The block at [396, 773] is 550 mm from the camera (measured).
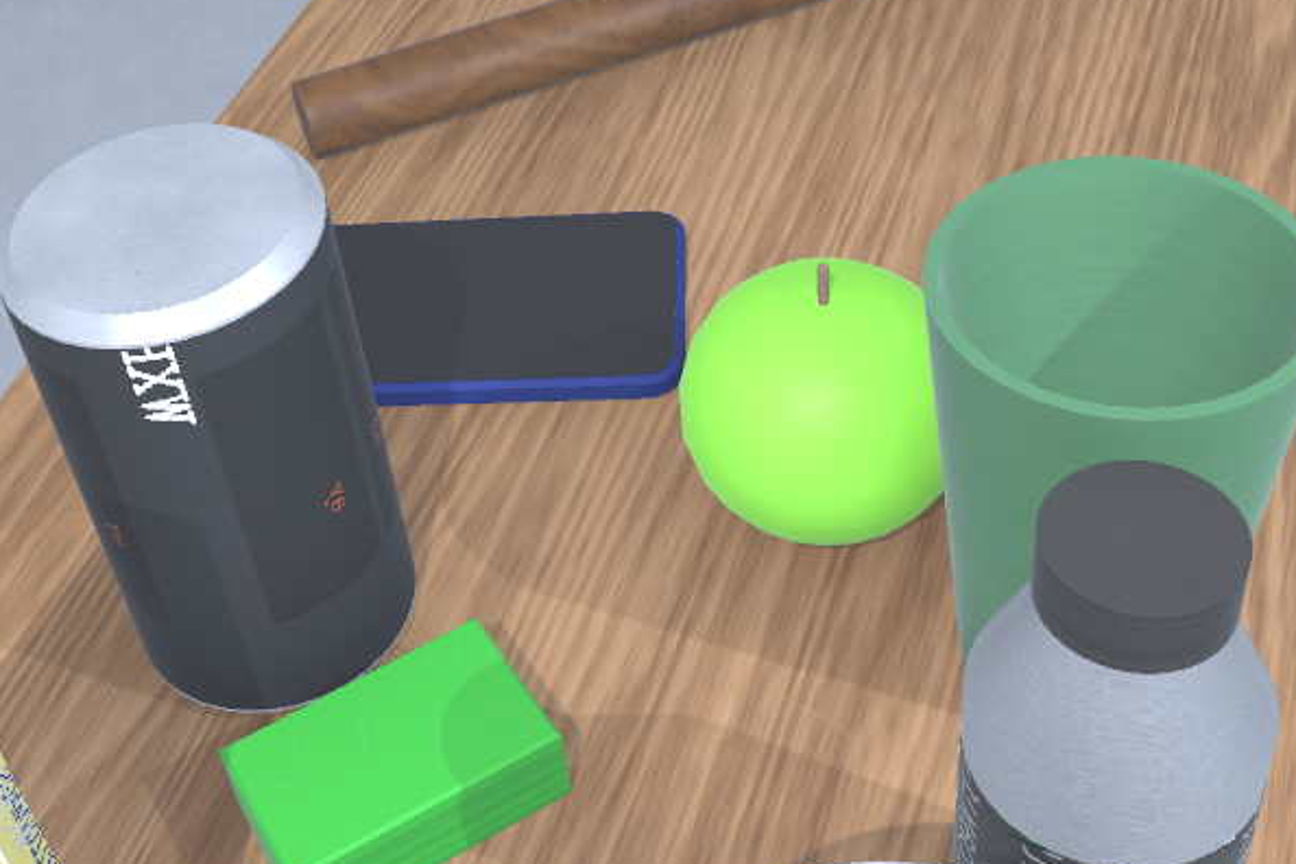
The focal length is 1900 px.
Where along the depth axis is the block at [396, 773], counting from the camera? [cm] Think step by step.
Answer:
Distance: about 55.0 cm (your figure)
No estimate is needed, so the answer is 55.0 cm.
